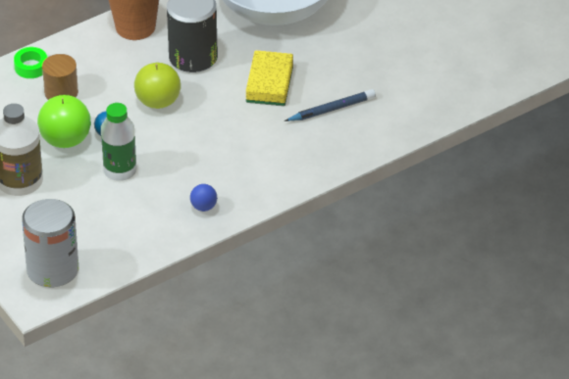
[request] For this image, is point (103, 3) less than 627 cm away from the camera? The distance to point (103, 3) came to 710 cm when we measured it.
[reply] No.
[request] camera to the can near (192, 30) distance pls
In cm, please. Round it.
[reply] 562 cm.
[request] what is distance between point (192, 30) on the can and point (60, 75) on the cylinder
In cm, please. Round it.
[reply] 25 cm.
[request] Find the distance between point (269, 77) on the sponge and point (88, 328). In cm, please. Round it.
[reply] 97 cm.
